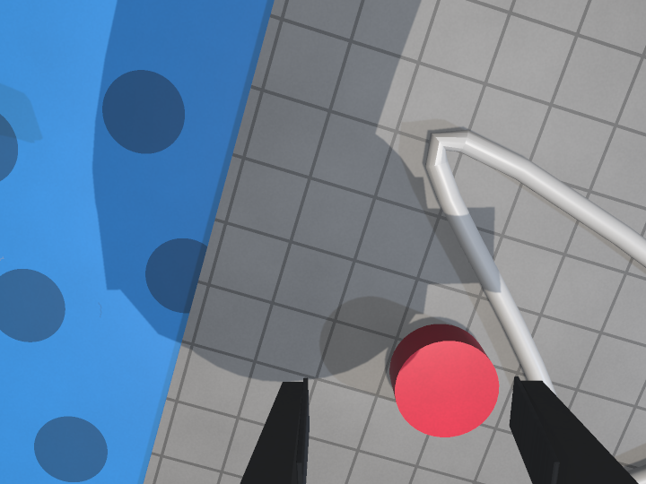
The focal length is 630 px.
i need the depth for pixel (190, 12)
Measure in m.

0.184

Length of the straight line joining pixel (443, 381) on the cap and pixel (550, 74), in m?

0.096

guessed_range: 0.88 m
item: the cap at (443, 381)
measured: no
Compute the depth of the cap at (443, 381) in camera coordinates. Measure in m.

0.191

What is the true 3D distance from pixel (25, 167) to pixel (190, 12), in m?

0.069

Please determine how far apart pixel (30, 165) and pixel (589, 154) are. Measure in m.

0.169

